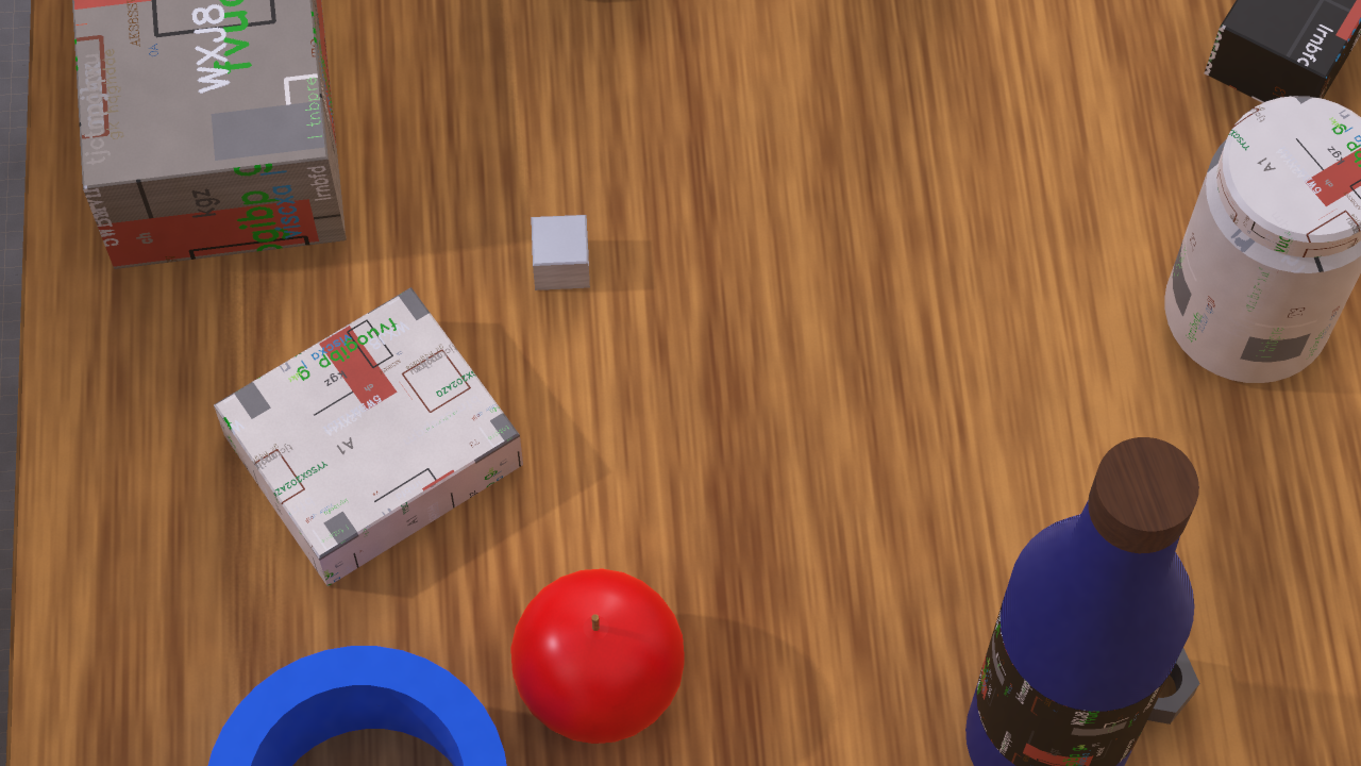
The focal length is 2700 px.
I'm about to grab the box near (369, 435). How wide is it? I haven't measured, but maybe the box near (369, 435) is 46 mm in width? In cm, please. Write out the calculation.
Depth ≈ 101.5 cm
Opposite edges: (267, 498), (472, 370)
Apparent span = √((472 − 267)² + (498 − 370)²) = 242 px
Physical span = depth × apparent span ÷ focal length = 101.5 × 242 ÷ 2700 = 9.1 cm
